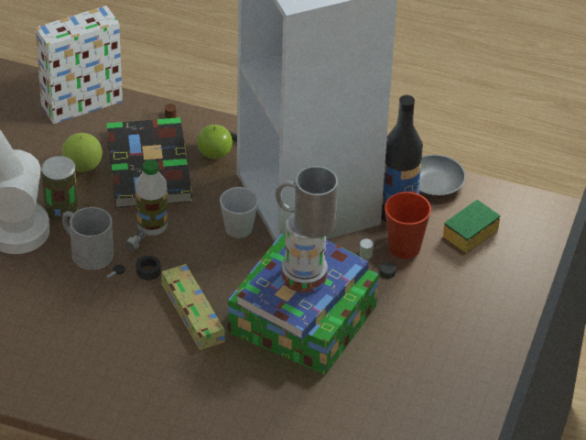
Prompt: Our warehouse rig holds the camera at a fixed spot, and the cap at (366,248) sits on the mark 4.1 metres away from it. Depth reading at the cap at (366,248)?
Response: The depth is 4.1 metres.

